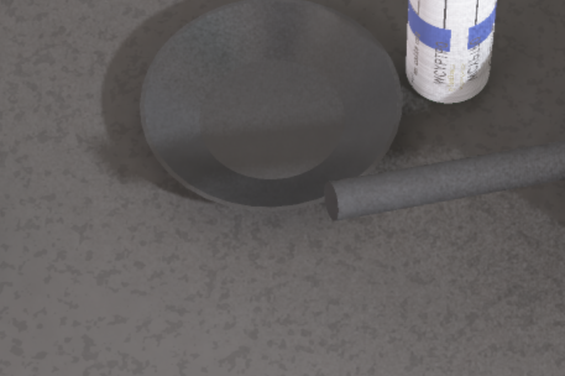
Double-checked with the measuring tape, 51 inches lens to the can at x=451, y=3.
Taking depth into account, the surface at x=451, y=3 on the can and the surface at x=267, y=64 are 7 inches apart.
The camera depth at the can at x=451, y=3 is 51 inches.
